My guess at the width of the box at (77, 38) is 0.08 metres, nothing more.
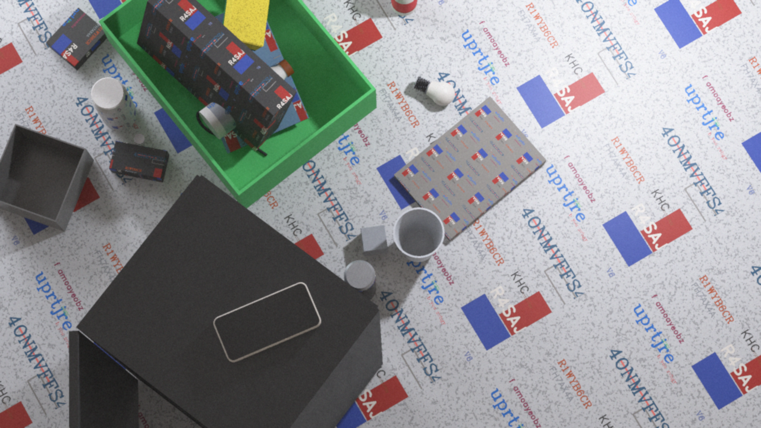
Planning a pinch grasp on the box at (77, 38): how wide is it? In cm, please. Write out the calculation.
Distance from the camera: about 320.6 cm
Edge pixels: (61, 56), (94, 21)
Apparent size = sqrt((94 - 61)^2 + (56 - 21)^2) = 48 px
Focal length: about 1780 px
Actual size = distance from the camera * apparent size / focal length = 320.6 * 48 / 1780 = 8.6 cm
